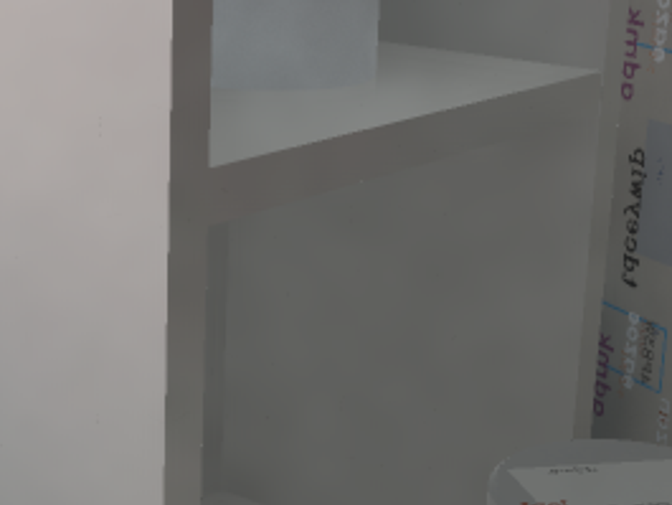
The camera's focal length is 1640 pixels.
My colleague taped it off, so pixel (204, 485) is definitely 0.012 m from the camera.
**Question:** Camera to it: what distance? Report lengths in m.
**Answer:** Roughly 0.732 m. The 0.012 m figure must have the wrong number or unit.

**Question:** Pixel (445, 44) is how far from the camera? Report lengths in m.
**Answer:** about 0.63 m

